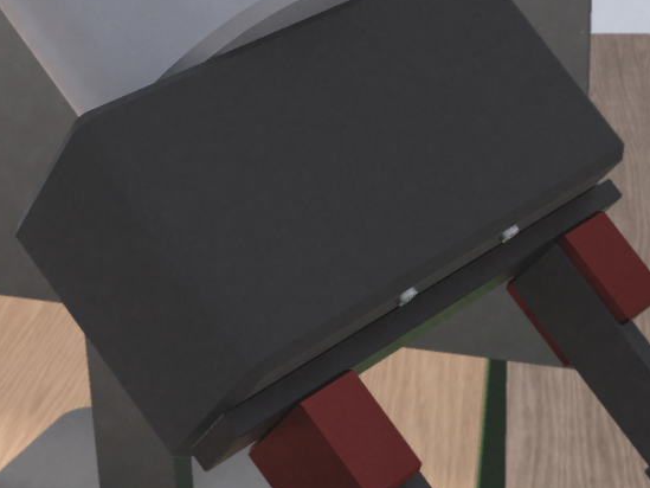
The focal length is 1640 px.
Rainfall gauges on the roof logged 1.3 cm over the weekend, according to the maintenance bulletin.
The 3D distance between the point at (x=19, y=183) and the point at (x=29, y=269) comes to 6 cm.
